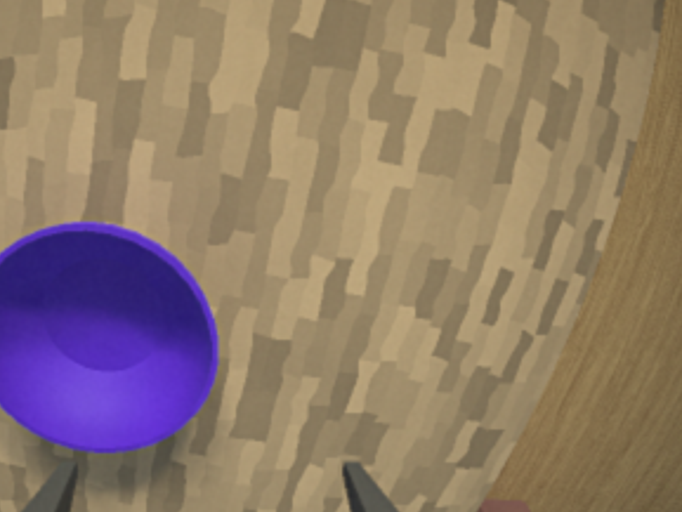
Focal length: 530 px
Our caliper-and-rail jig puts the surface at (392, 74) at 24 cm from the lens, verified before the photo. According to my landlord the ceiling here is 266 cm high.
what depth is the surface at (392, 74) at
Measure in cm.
Based on your figure, 24 cm.
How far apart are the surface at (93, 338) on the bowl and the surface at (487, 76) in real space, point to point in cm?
24 cm
